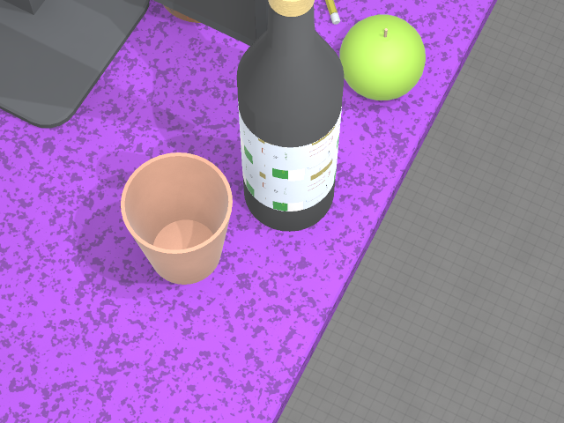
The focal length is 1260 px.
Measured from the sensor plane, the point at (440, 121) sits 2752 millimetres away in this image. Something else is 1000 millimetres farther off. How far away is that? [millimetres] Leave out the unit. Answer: 3752
